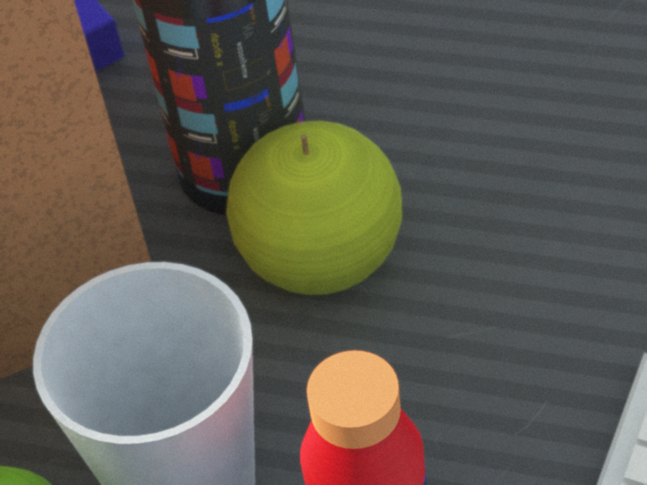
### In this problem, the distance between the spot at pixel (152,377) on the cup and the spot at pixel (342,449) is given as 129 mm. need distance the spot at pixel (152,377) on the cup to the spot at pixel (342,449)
129 mm.

